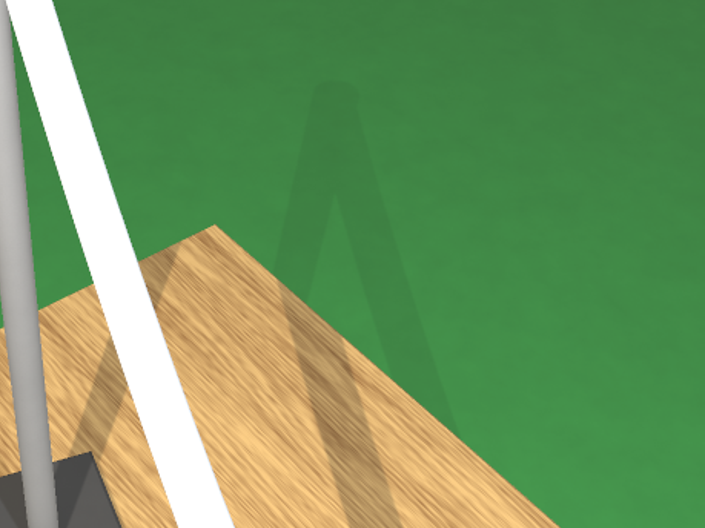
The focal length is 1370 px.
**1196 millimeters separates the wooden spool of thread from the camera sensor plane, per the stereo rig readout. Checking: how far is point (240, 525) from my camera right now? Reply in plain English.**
Along the camera's viewing axis, point (240, 525) is 739 millimeters out.

